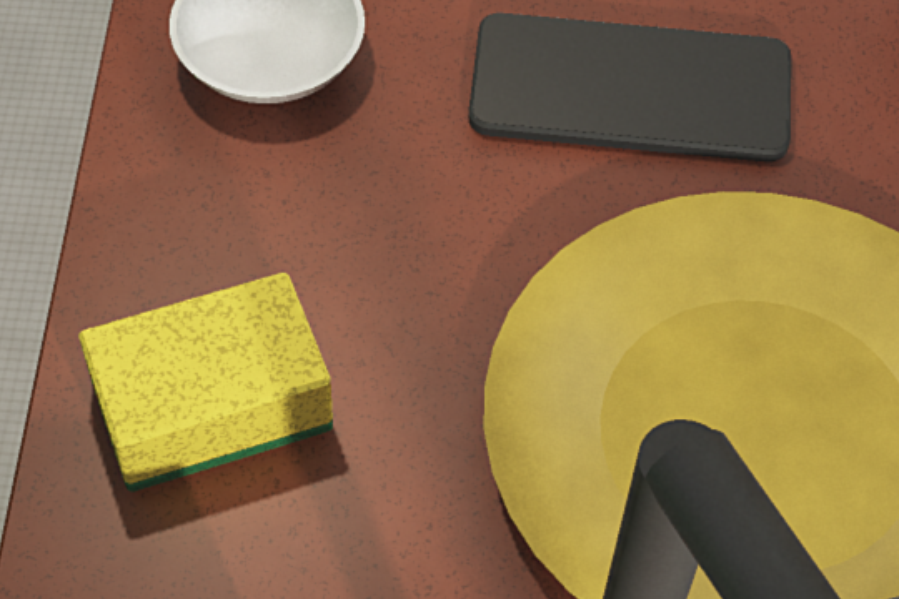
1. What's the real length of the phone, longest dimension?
Around 5.7 in long.
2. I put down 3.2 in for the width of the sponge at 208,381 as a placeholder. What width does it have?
I'd say 3.5 in.
